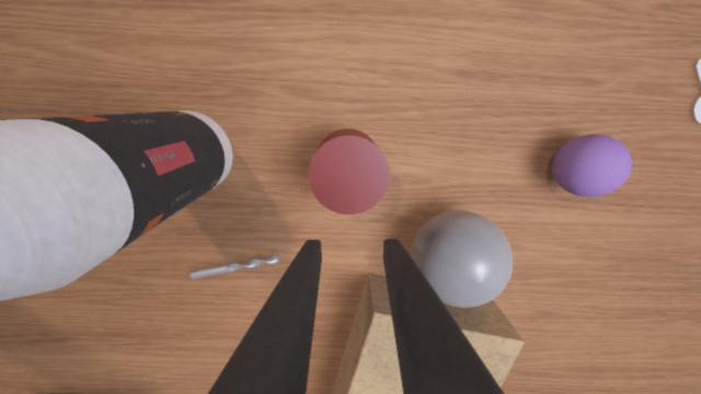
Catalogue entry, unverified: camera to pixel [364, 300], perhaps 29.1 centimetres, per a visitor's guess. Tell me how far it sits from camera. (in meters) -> 0.241 metres
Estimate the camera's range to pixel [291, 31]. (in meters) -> 0.195 metres
